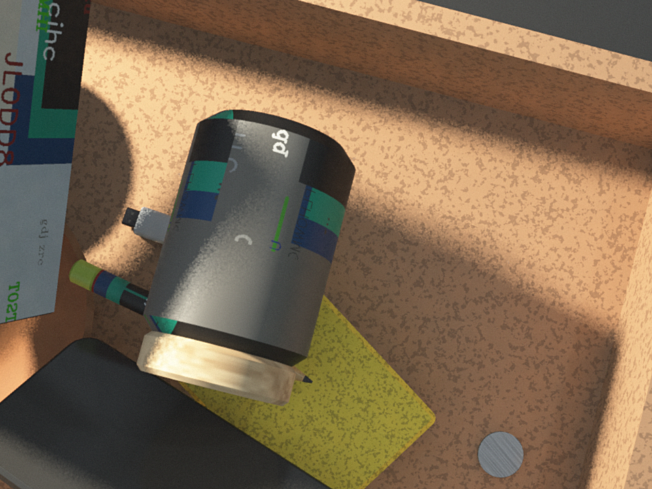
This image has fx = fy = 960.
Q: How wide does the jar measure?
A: Around 6.1 cm across.
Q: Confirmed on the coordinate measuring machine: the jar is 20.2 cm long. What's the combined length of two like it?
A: That comes to 40.4 cm.
